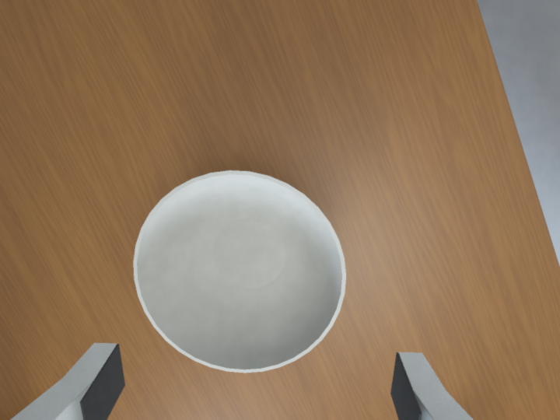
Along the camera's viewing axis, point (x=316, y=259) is 34.1 centimeters out.
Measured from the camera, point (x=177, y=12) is 32.7 centimeters away.
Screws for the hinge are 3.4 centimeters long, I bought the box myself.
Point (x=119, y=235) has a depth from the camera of 37.5 centimeters.
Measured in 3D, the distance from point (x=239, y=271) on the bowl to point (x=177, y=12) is 23.7 centimeters.
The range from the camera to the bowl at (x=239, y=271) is 36.9 centimeters.
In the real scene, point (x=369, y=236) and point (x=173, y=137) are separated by 20.2 centimeters, point to point.
